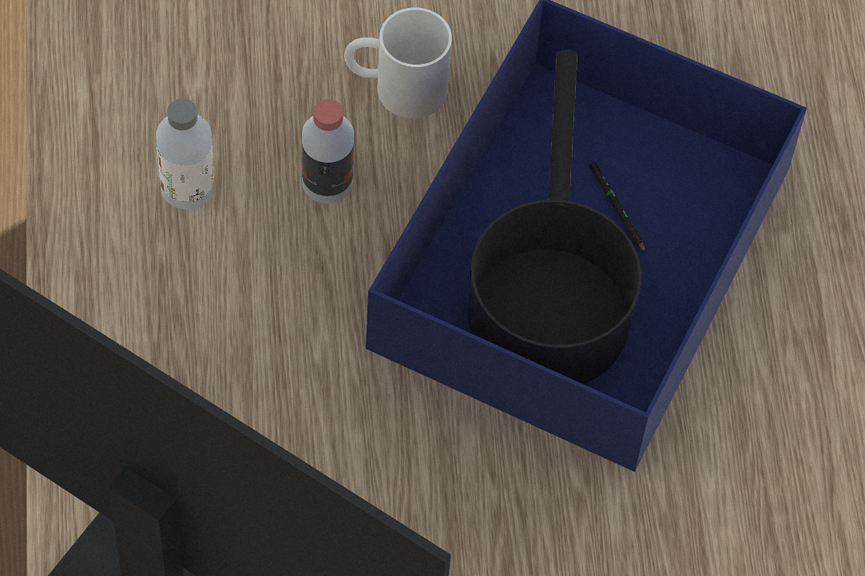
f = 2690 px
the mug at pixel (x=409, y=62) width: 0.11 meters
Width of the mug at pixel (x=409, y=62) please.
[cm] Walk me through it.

Actual span ≈ 11.0 cm (your figure)
No estimate is needed, so the answer is 11.0 cm.
